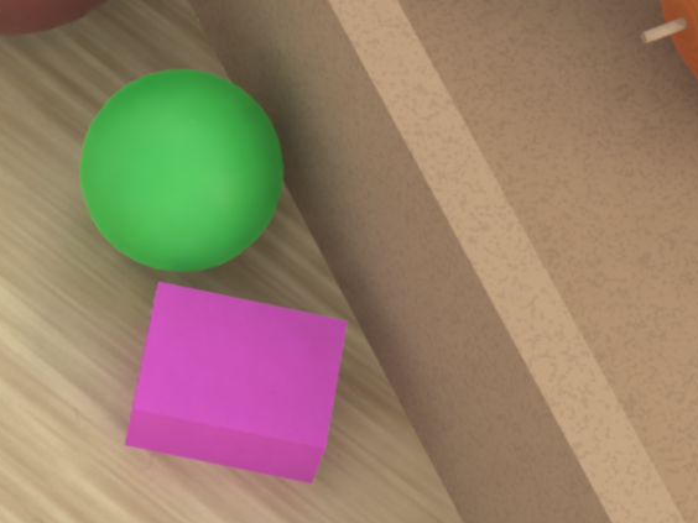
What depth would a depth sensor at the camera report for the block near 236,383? 68.1 centimetres
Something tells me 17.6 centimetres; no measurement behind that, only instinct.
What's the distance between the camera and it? 68.1 centimetres
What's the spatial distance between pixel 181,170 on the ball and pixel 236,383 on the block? 4.5 centimetres
